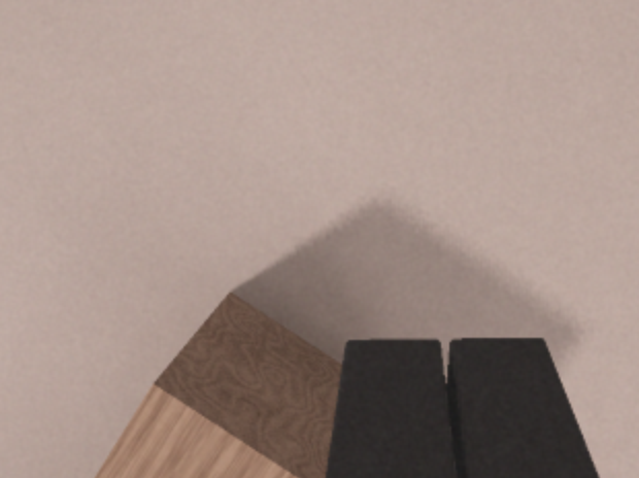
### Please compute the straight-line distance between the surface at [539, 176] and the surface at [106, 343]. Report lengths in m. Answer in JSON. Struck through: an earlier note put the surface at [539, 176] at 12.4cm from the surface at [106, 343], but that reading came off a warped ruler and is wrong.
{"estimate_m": 0.111}

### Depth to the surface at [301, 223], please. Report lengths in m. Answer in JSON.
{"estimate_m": 0.222}

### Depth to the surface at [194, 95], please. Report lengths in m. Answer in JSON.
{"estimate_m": 0.218}

